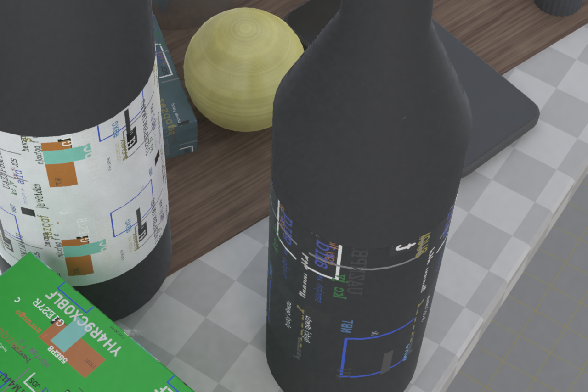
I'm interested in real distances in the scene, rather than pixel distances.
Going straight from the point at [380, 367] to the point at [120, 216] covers 5.3in.
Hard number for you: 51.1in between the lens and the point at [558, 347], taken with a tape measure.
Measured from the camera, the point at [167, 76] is 26.1in away.
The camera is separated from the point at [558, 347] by 51.1in.
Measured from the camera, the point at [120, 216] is 21.5in away.
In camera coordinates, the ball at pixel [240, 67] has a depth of 24.8in.
